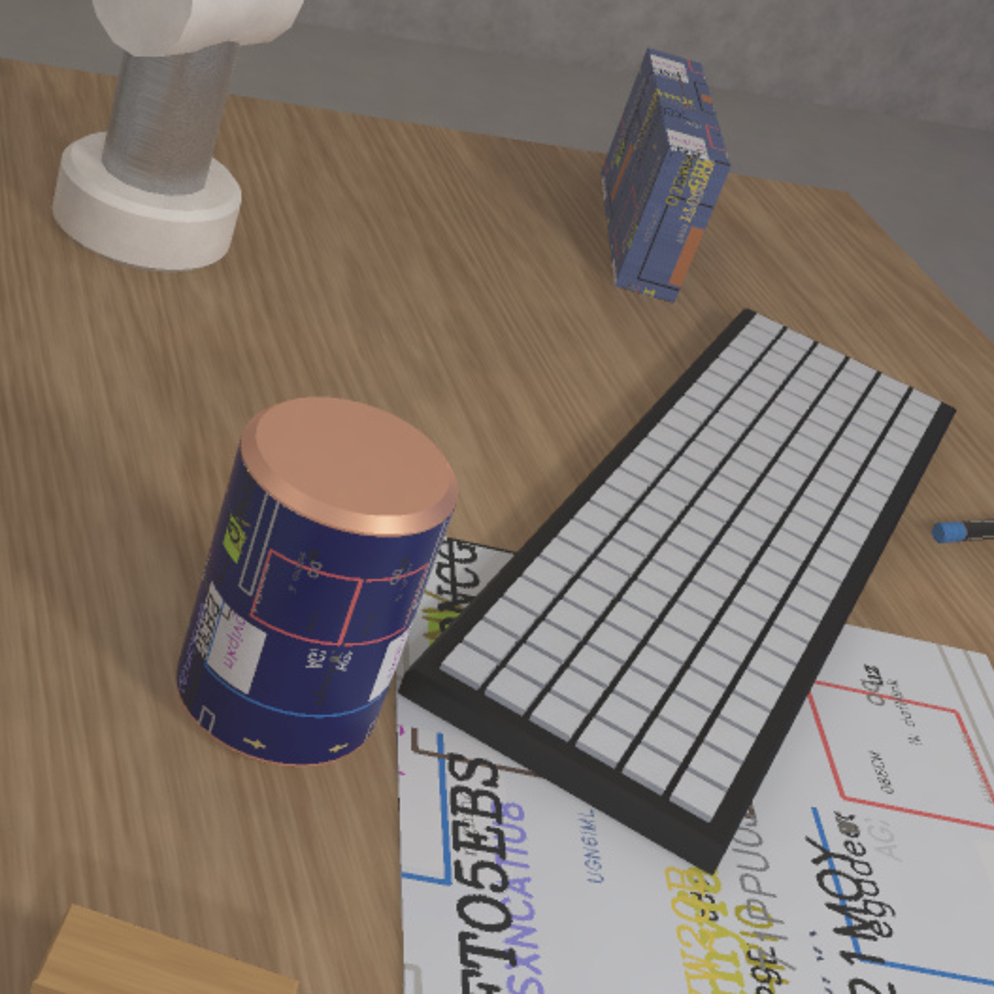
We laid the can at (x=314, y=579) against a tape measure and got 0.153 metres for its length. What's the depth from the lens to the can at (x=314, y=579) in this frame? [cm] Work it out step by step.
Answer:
Real size: about 15.3 cm, as given
Edges: (252, 756), (369, 406)
Size in pixels = sqrt((369 - 252)^2 + (756 - 406)^2) = 369 px
Focal length: about 1730 px
Depth = focal length * real size / size in pixels = 1730 * 15.3 / 369 = 71.7 cm
